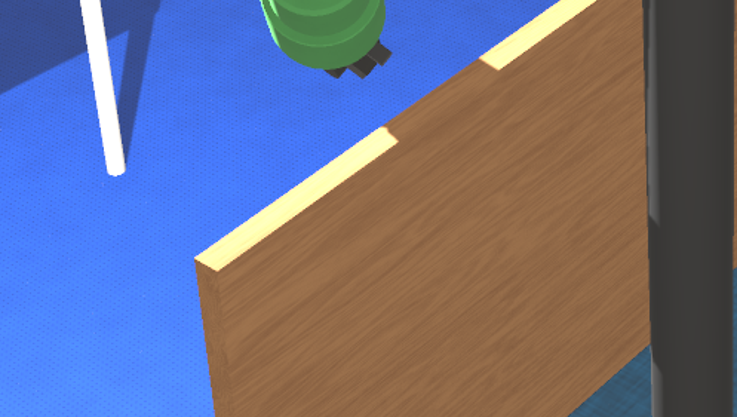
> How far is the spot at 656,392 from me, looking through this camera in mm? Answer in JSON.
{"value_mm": 1202}
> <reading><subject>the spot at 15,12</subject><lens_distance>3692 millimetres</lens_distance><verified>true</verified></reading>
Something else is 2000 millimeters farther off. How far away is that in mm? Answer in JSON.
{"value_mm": 5692}
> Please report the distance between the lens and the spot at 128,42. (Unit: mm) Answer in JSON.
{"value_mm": 3603}
